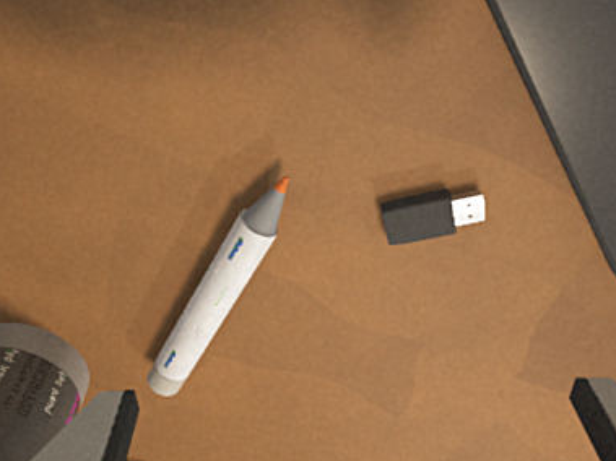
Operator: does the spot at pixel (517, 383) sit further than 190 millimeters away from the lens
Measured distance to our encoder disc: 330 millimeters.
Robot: Yes
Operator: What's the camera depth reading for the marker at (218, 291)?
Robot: 237 millimeters
